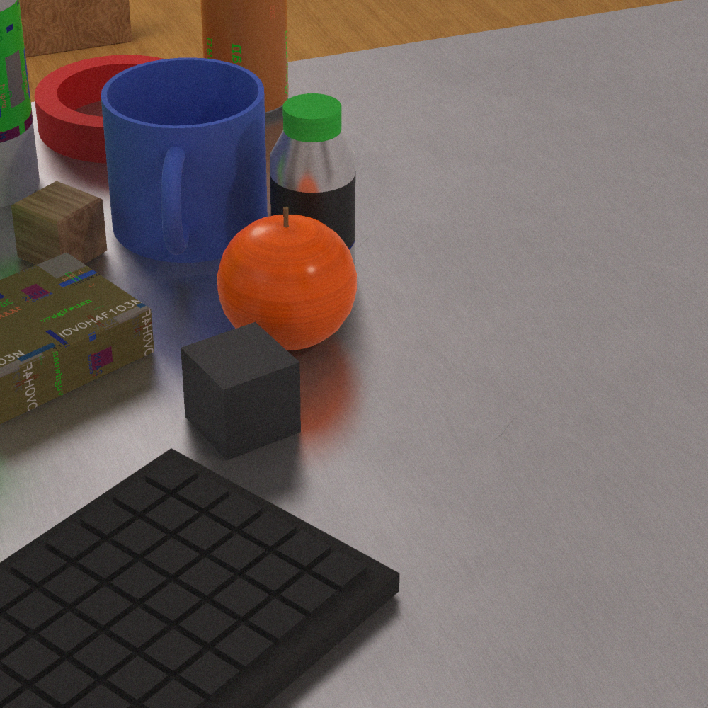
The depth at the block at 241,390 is 0.734 m.
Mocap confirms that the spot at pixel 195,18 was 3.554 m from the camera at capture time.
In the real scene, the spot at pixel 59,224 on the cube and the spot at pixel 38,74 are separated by 2.547 m, point to point.
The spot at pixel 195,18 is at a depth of 3.554 m.
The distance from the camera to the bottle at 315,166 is 0.838 m.
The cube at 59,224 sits 0.861 m from the camera.
